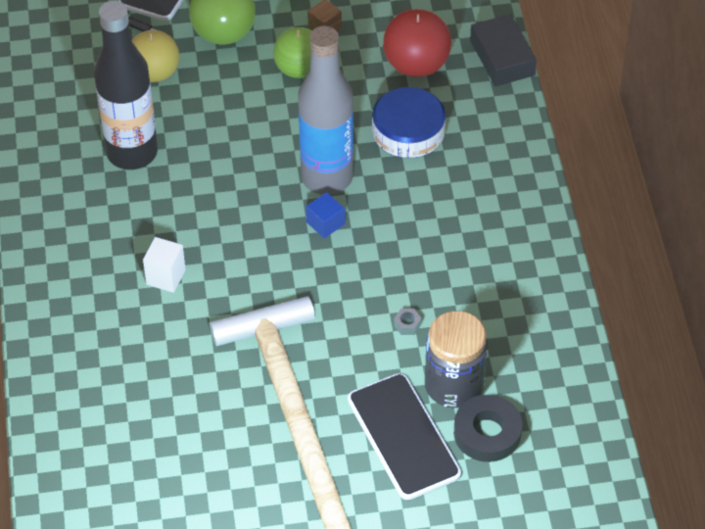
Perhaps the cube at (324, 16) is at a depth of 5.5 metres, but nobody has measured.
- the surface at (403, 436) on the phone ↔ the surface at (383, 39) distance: 0.5 metres
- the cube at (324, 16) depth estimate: 2.5 metres
